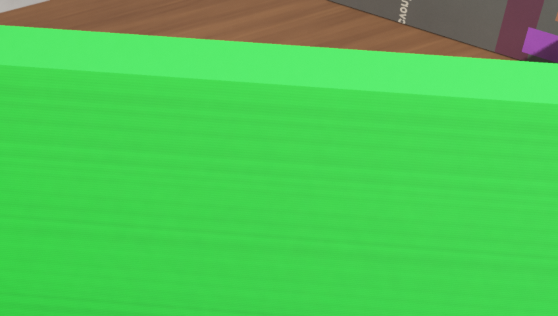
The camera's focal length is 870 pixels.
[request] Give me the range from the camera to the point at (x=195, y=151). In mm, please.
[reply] About 140 mm
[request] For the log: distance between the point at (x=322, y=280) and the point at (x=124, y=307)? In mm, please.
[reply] About 41 mm
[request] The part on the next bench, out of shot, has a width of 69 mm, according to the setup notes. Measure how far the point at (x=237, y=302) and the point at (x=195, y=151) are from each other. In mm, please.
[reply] About 41 mm
